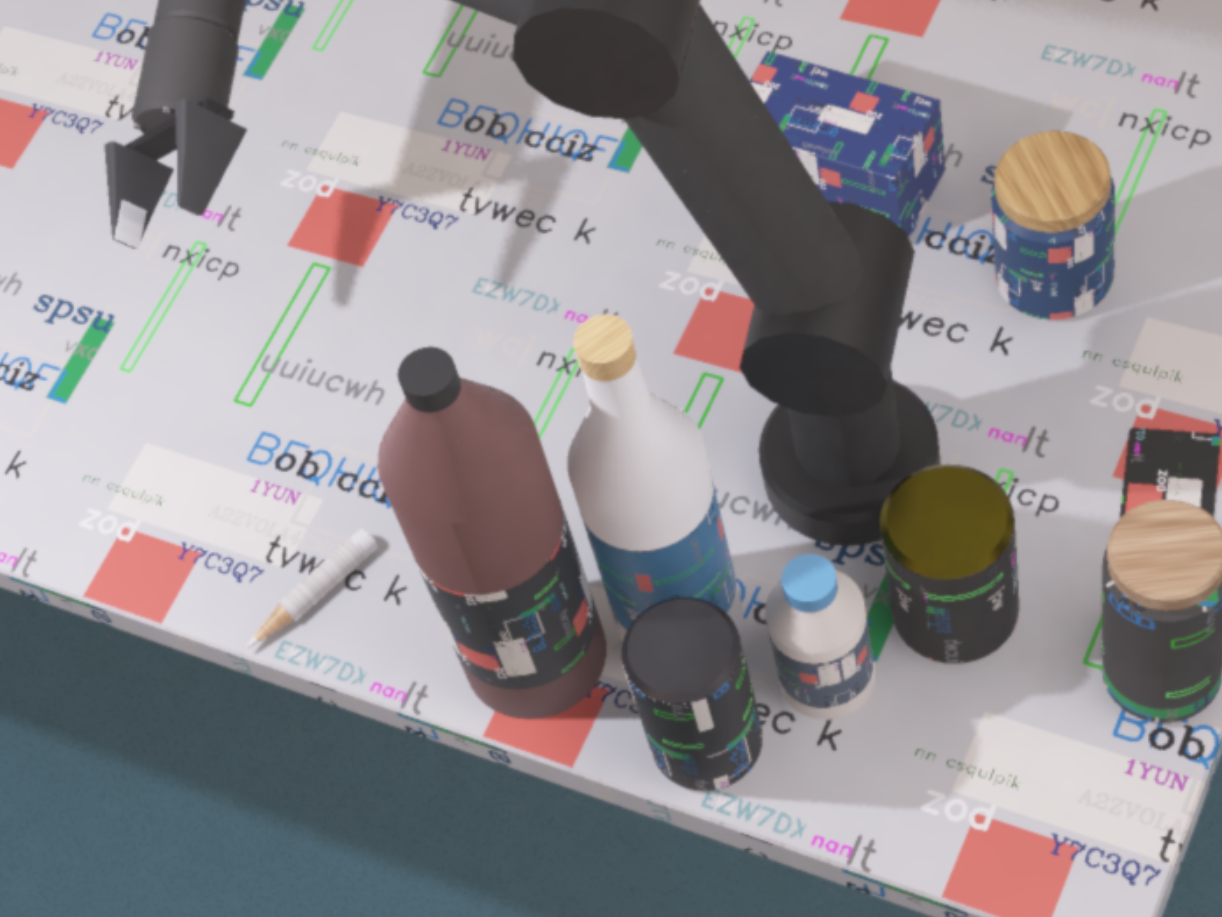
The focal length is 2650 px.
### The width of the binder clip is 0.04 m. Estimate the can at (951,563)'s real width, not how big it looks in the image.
0.07 m

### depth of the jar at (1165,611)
1.39 m

